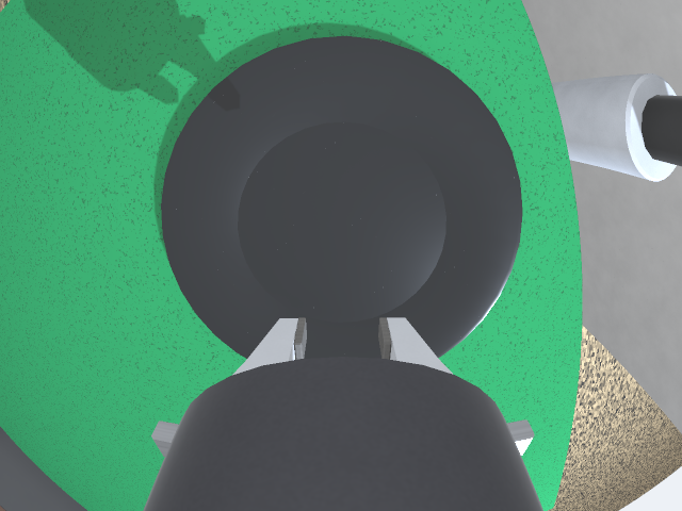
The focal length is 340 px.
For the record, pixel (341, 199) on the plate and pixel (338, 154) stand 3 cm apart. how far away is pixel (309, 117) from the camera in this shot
Around 20 cm

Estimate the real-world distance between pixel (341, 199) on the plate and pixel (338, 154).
3 cm

